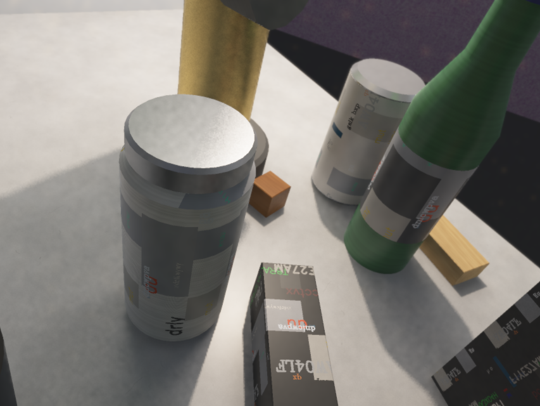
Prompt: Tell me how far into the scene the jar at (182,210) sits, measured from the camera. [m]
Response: 0.181 meters.

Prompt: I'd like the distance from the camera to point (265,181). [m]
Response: 0.362 meters.

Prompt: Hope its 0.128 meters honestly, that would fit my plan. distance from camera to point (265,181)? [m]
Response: 0.362 meters.

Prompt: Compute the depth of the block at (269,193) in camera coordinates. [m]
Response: 0.352 meters.

